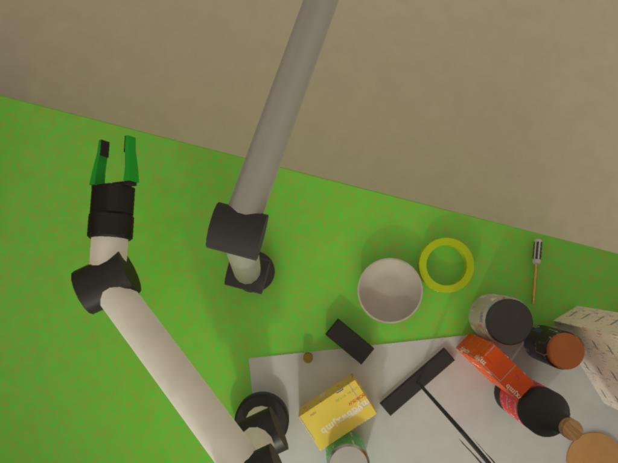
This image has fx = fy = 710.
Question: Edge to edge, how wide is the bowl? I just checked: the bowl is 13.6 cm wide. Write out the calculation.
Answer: True size = 13.6 cm (as stated)
So the width is 13.6 cm.
